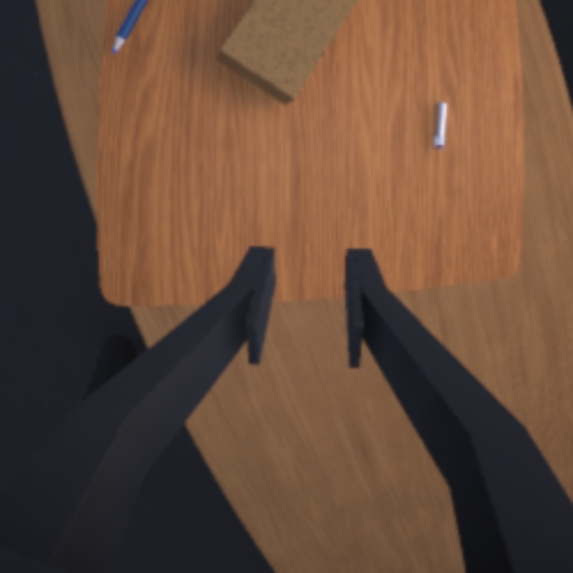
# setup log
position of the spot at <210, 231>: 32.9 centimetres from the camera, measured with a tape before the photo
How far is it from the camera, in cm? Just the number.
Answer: 32.9
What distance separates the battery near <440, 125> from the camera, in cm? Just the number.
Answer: 34.2
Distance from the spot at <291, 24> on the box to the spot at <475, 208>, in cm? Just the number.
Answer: 22.2
